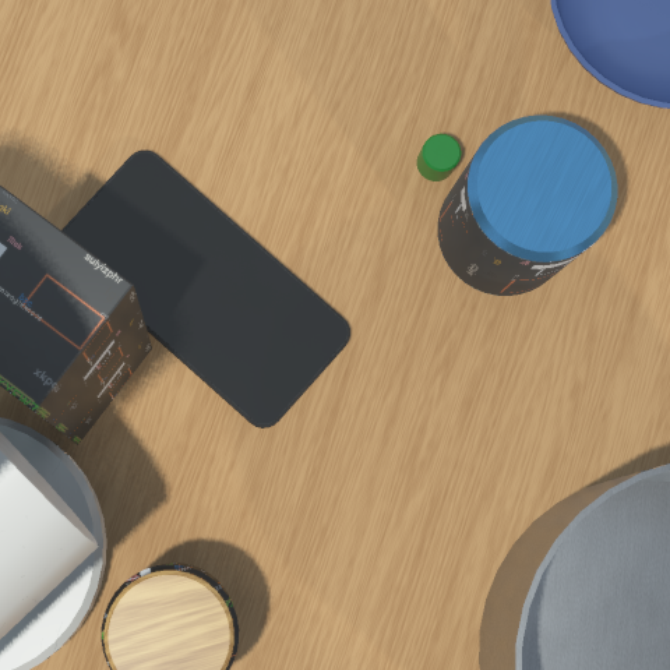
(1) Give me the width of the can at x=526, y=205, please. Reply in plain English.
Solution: Roughly 2.8 inches.
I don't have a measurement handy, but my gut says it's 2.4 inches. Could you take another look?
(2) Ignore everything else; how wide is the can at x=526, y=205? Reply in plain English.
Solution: Something like 2.8 inches.
